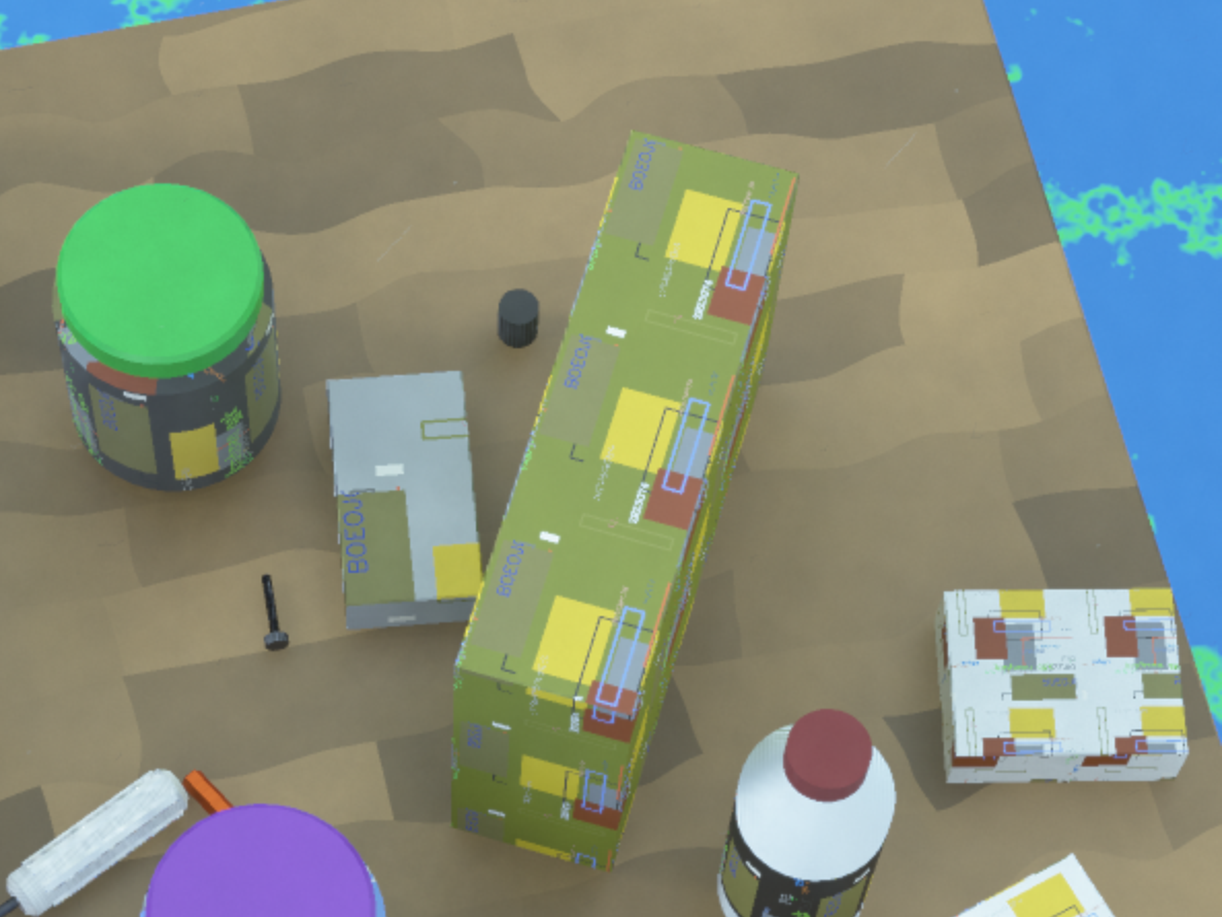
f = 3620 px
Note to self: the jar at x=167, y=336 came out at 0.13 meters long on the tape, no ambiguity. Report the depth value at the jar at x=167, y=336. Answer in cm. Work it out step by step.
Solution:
Real size: about 13.0 cm (given)
Opposite edges: (141, 185), (198, 487)
Size in the image = sqrt((198 - 141)^2 + (487 - 185)^2) = 307 px
Depth = focal length * real size / size in the image = 3620 * 13.0 / 307 = 153.3 cm
